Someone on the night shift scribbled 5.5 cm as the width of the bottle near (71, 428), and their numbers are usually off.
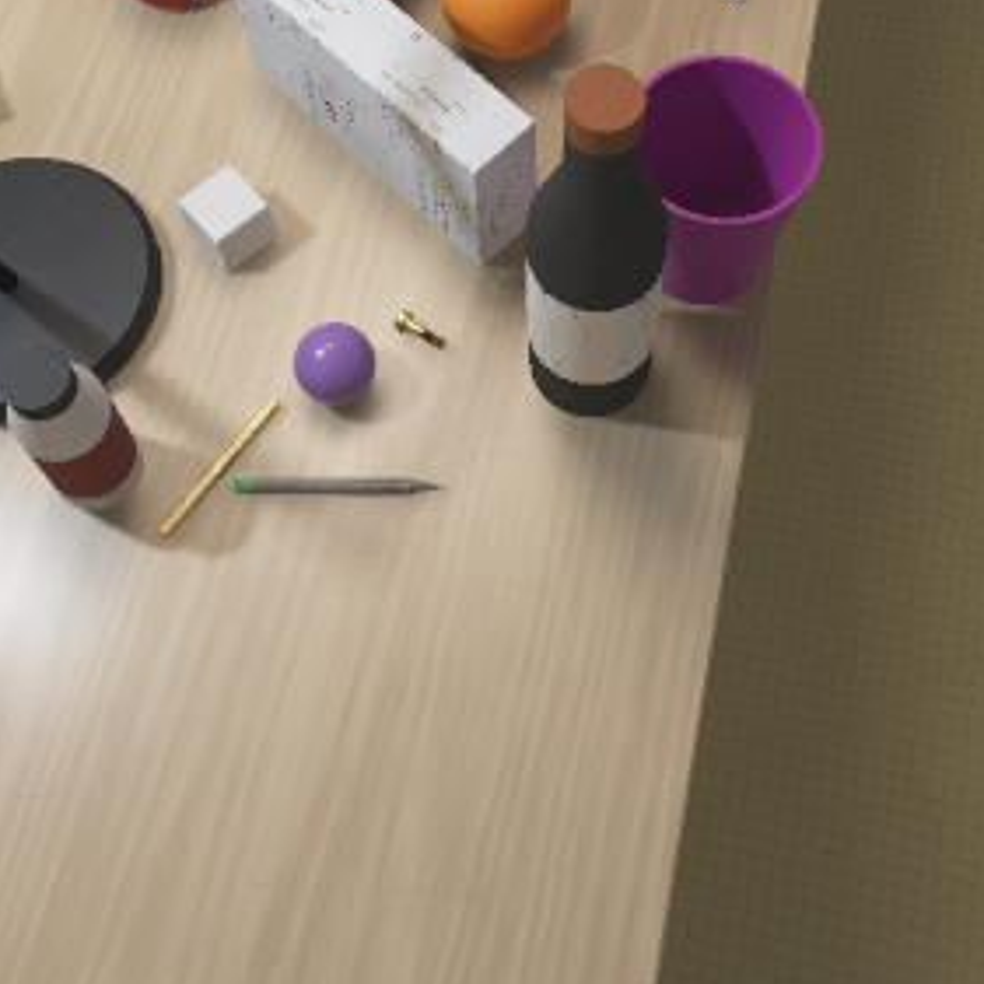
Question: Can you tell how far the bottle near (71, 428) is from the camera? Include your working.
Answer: True size ~ 3.9 cm
Edge pixels: (29, 452), (108, 399)
Apparent size = sqrt((108 - 29)**2 + (452 - 399)**2) = 95 px
Focal length ~ 1590 px
Depth = focal length * true size / apparent size = 1590 * 3.9 / 95 = 65.3 cm
